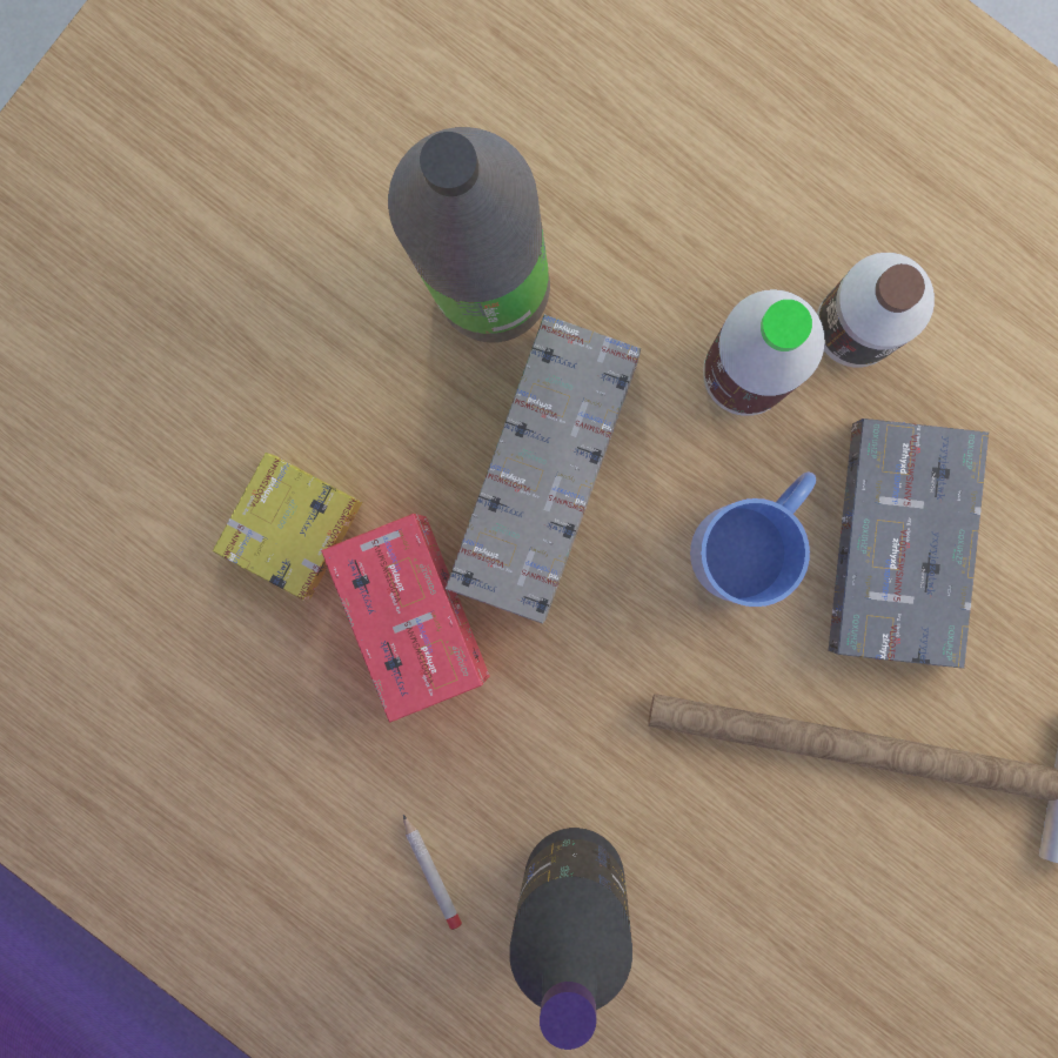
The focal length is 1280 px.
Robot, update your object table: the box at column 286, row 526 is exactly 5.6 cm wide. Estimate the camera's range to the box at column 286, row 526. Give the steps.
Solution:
True size ~ 5.6 cm (from the question)
Edges: (239, 500), (326, 547)
Size in pixels = sqrt((326 - 239)**2 + (547 - 500)**2) = 99 px
Depth = focal length * true size / size in pixels = 1280 * 5.6 / 99 = 72.4 cm
